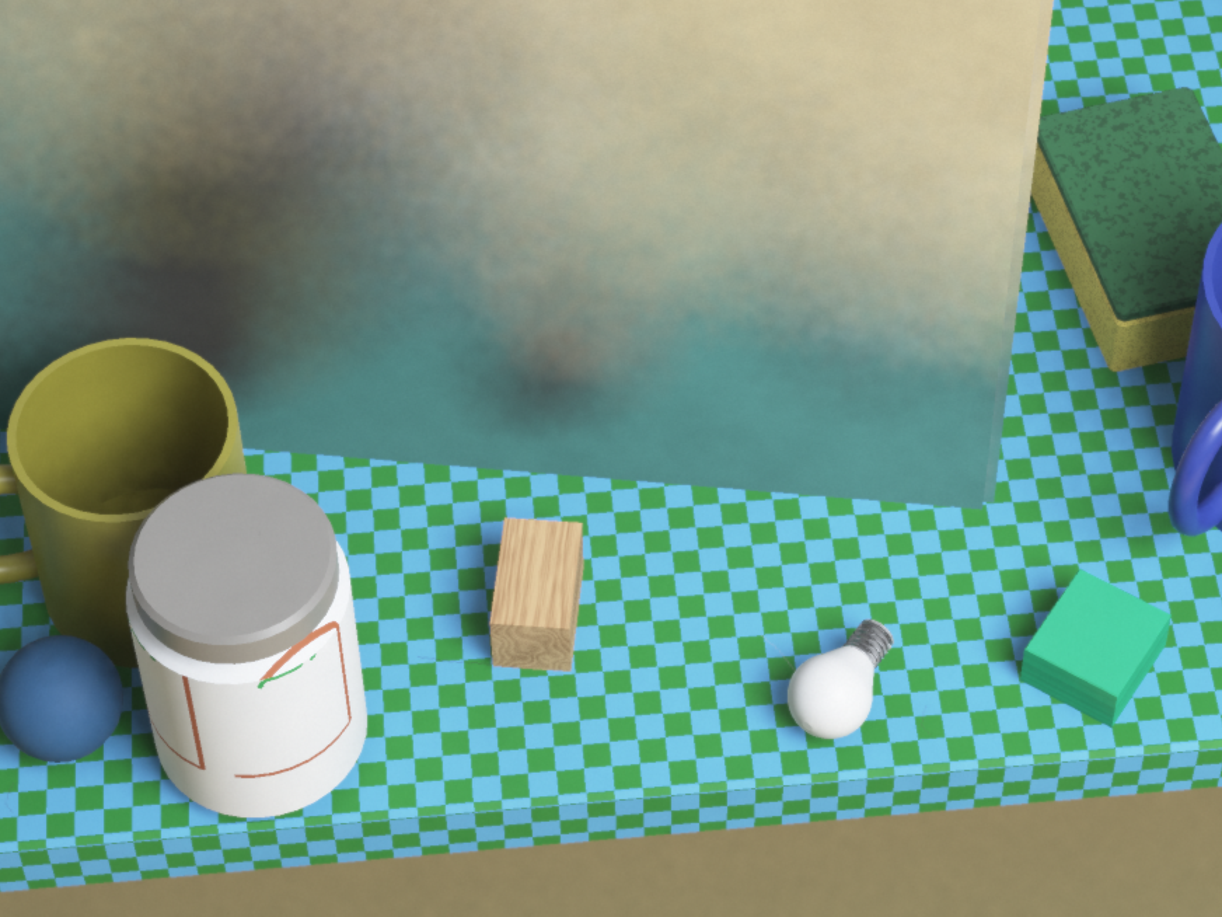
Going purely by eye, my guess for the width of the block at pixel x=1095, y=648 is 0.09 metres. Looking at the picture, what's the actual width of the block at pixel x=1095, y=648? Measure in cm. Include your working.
Distance ≈ 122.8 cm
Endpoints: (1044, 620), (1146, 673)
Apparent span = √((1146 − 1044)² + (673 − 620)²) = 115 px
Focal length ≈ 3570 px
Physical span = distance × apparent span / focal length = 122.8 × 115 / 3570 = 4.0 cm
